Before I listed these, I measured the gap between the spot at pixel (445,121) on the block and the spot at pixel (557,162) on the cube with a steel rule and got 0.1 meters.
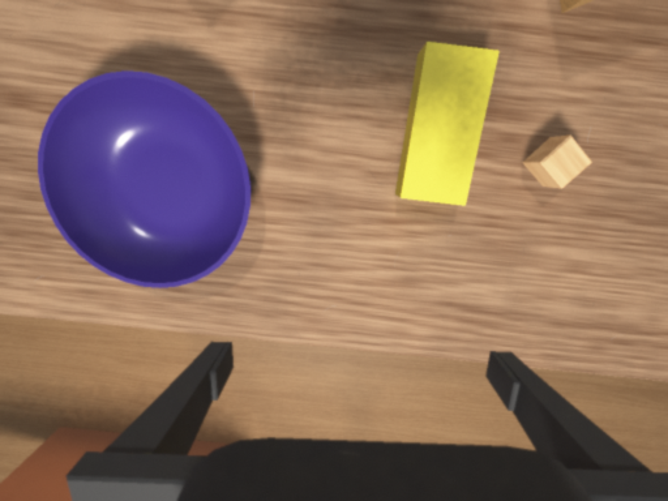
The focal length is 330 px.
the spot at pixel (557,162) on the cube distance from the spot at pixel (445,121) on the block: 0.1 meters
